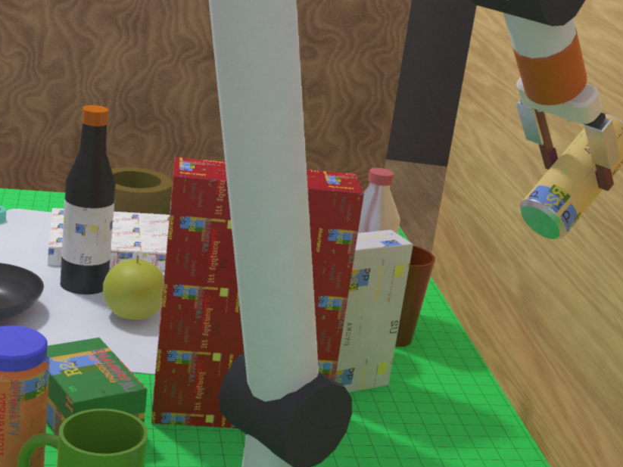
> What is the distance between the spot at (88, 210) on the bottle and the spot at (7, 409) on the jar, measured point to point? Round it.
0.45 metres
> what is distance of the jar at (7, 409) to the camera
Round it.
0.93 metres
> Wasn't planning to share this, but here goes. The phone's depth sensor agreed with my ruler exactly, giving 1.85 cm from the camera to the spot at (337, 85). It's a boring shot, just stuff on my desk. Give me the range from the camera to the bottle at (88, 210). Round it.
1.35 metres
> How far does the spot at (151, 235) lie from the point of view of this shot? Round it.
1.52 metres
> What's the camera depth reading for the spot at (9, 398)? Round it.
0.93 metres
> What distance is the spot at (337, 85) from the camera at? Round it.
It looks closer to 1.85 metres, so I'd double-check that 1.85 cm.
